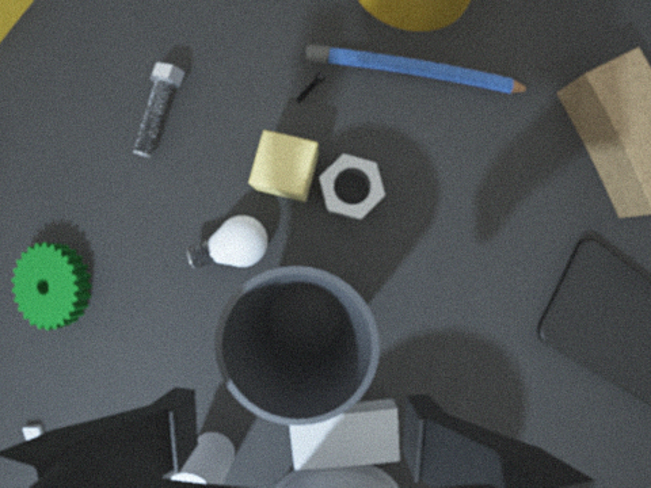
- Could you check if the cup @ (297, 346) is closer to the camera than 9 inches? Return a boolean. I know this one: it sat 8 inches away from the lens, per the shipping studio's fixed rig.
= True
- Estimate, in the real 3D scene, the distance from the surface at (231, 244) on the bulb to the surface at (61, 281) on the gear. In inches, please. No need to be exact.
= 4
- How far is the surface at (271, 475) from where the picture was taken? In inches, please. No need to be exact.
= 8
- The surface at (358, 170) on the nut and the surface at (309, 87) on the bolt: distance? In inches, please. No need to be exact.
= 2
